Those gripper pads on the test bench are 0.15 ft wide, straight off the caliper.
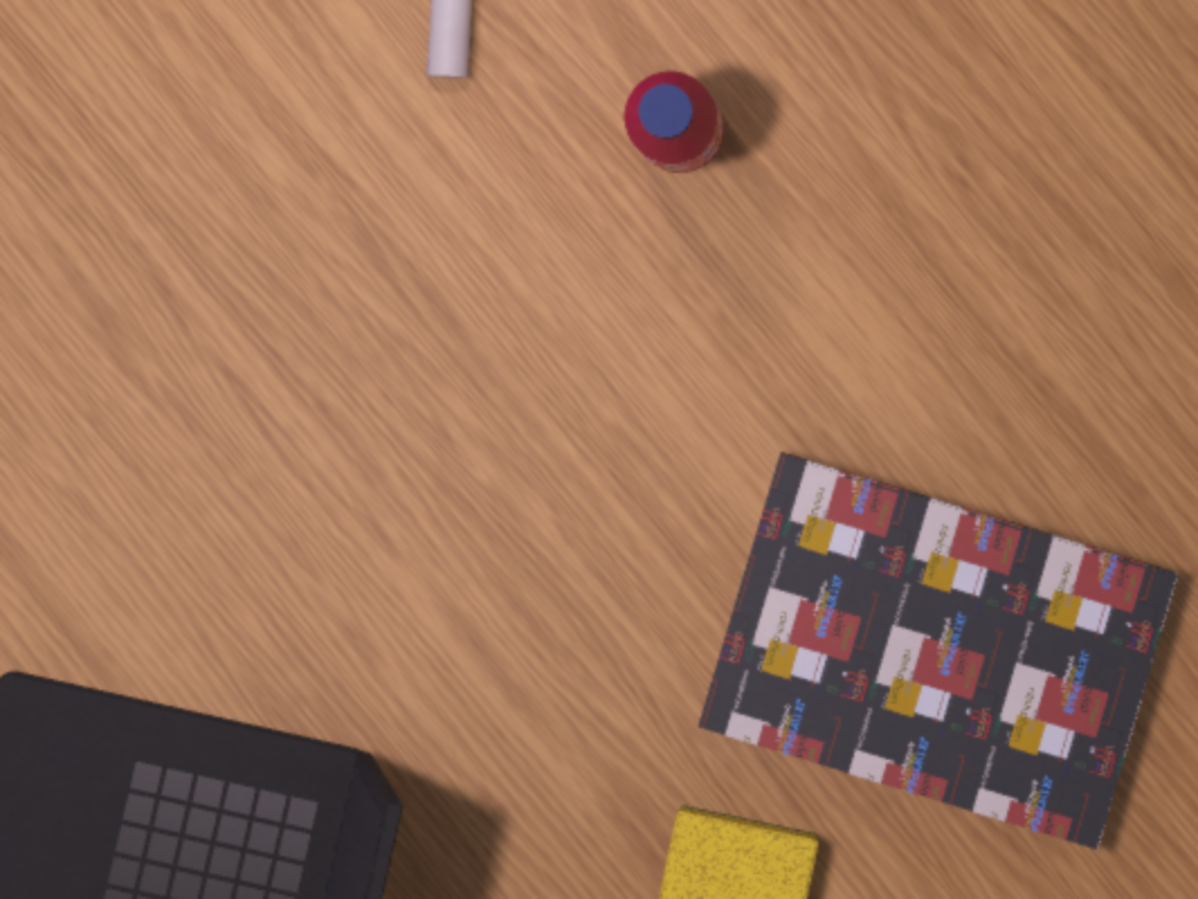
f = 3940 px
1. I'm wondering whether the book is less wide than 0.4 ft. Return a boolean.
False
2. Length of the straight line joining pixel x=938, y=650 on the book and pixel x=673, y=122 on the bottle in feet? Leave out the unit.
1.2
